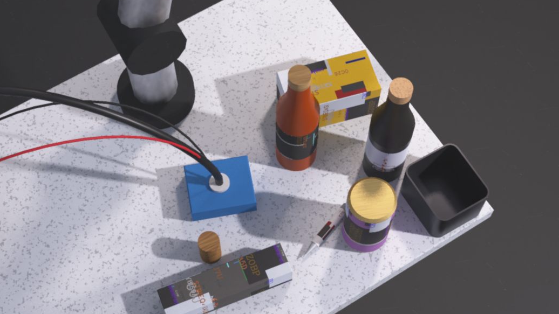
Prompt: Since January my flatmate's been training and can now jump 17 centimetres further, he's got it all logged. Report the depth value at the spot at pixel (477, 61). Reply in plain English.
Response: Looks like 231 centimetres.

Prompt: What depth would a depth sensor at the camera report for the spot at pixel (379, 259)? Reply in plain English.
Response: Around 136 centimetres.

